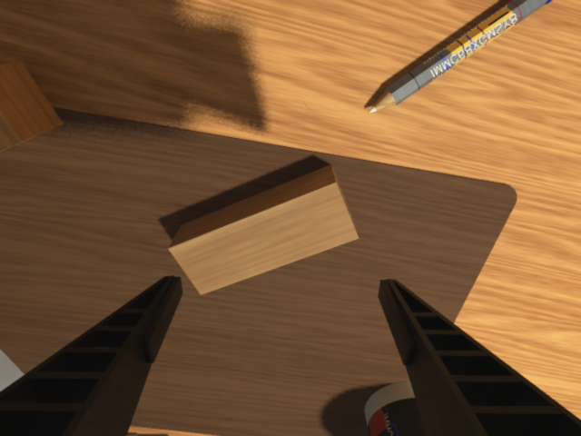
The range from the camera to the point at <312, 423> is 32.2 cm.
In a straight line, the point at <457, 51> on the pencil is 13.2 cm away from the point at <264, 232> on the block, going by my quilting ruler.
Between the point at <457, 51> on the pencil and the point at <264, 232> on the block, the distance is 13.2 cm.
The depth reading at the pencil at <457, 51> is 17.3 cm.
